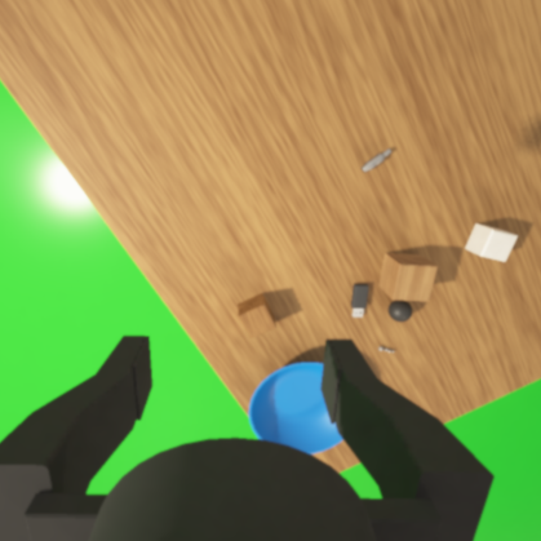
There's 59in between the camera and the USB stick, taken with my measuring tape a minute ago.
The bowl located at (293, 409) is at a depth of 19.9in.
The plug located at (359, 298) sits 17.9in from the camera.
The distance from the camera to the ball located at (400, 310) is 17.6in.
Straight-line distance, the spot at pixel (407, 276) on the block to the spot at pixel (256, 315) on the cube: 6.6in.
